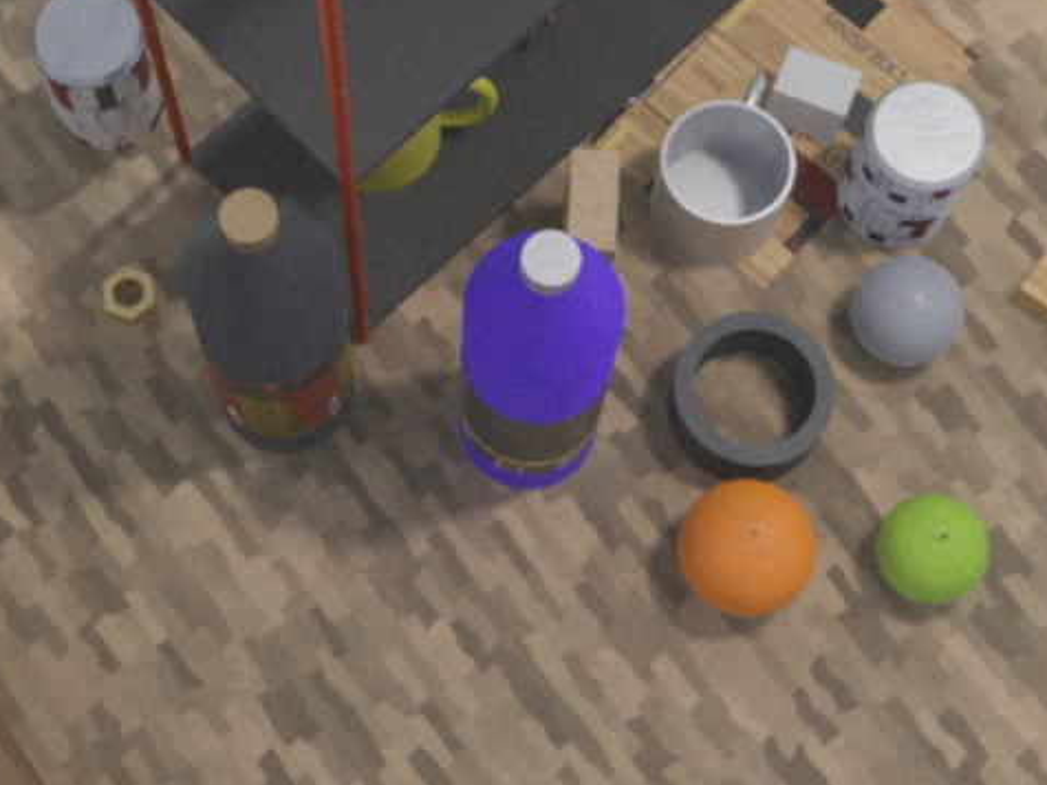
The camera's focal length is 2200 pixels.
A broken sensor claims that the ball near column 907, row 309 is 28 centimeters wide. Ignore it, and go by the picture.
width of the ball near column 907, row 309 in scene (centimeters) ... 7
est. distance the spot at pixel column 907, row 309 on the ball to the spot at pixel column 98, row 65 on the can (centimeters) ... 53
